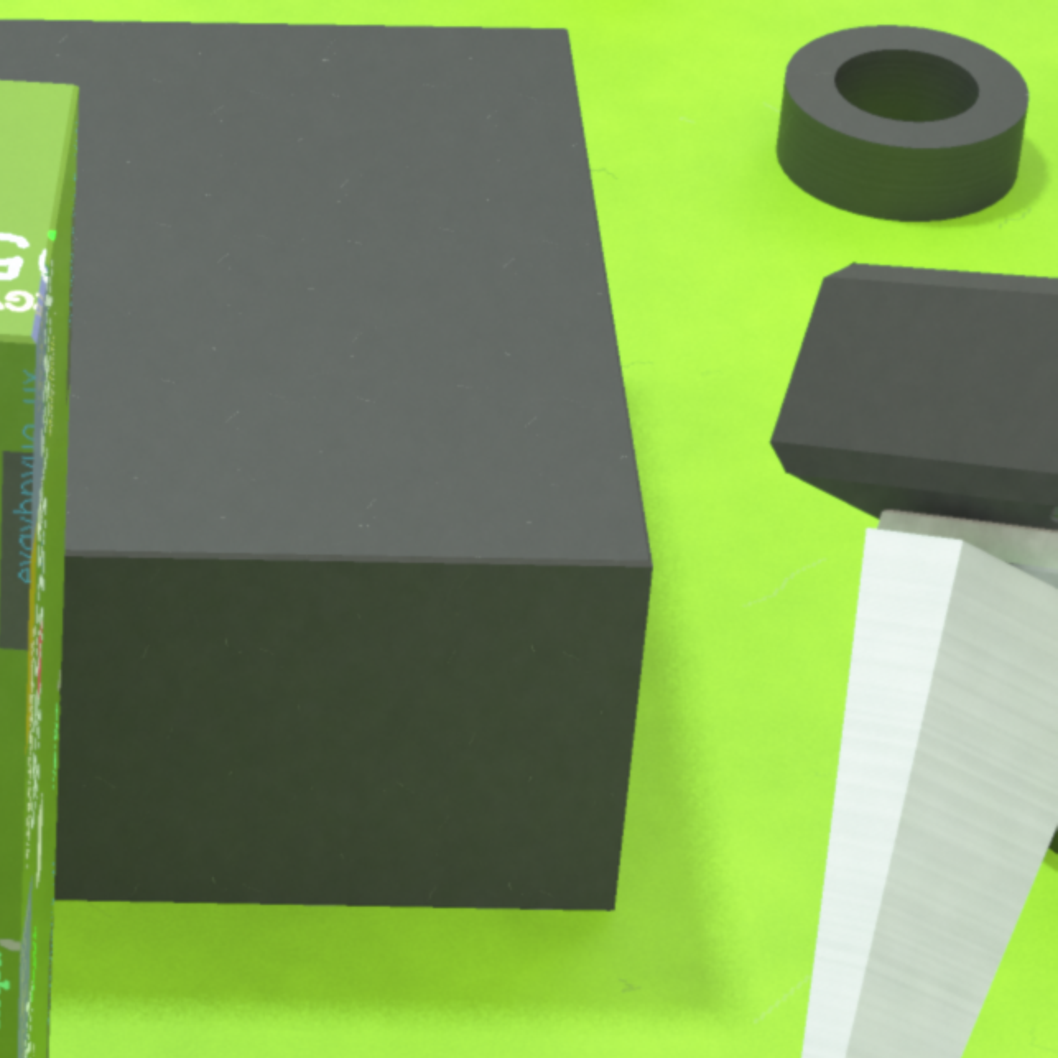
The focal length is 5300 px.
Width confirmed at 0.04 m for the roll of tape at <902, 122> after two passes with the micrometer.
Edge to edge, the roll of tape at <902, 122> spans 0.04 m.
